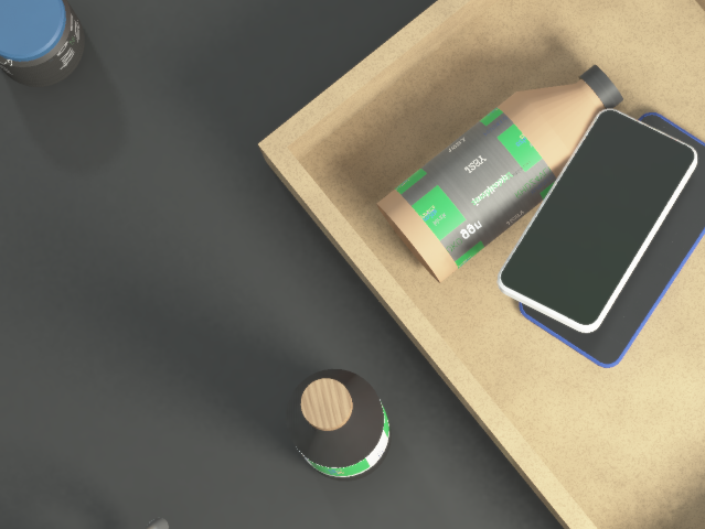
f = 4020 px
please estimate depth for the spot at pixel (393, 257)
2.64 metres

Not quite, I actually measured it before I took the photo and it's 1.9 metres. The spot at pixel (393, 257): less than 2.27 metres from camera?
Yes

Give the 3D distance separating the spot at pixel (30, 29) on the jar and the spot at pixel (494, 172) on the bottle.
0.22 metres

